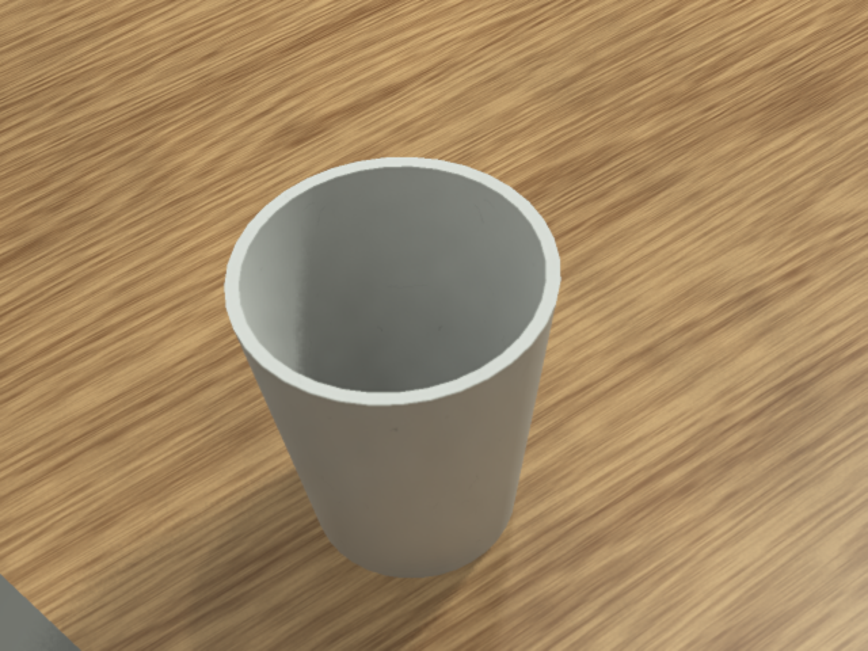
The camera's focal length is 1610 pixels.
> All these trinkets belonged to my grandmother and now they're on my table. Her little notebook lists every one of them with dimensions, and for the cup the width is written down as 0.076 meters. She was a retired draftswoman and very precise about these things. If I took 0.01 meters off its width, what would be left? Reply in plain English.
That would be 0.066 meters.
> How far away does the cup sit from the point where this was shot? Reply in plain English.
0.449 meters from the camera.
